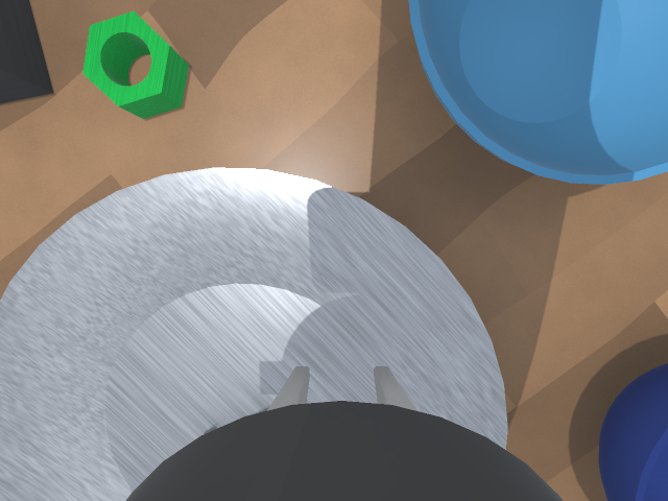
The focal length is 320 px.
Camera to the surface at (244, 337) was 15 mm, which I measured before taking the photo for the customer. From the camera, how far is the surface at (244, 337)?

Roughly 15 centimetres. The 15 mm figure must have the wrong number or unit.

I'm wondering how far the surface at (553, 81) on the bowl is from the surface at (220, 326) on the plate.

19 centimetres

